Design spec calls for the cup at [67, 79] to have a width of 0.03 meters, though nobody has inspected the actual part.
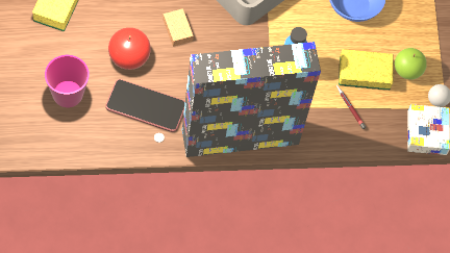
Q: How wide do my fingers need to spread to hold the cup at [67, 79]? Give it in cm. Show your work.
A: Distance ≈ 258.7 cm
Edge pixels: (46, 81), (86, 81)
Apparent size = 86 − 46 = 40 px
Focal length ≈ 1390 px
Physical size = distance × apparent size / focal length = 258.7 × 40 / 1390 = 7.4 cm
